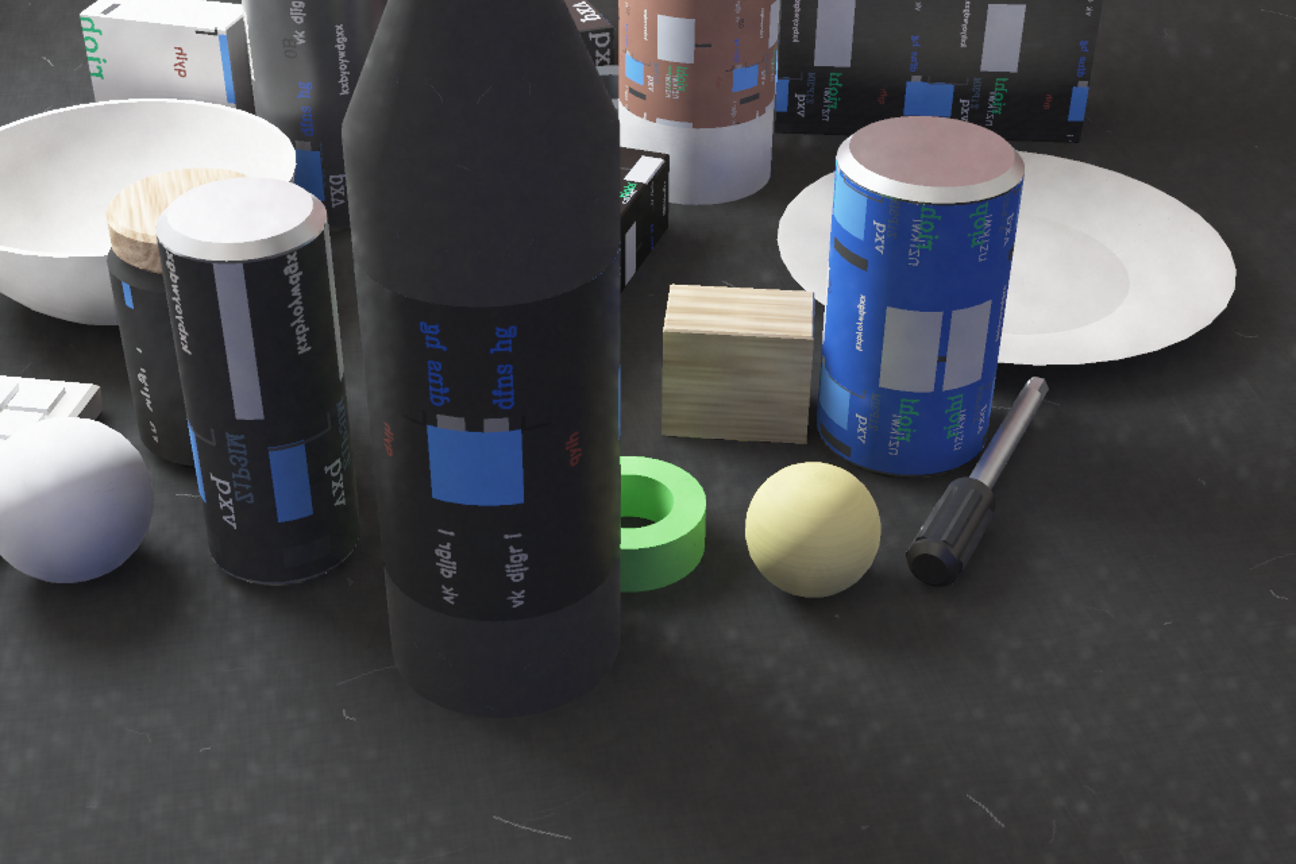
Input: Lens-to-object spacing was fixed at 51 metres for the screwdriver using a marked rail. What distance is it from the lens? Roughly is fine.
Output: That 51 metres doesn't fit this picture. I'd estimate 0.62 metres.
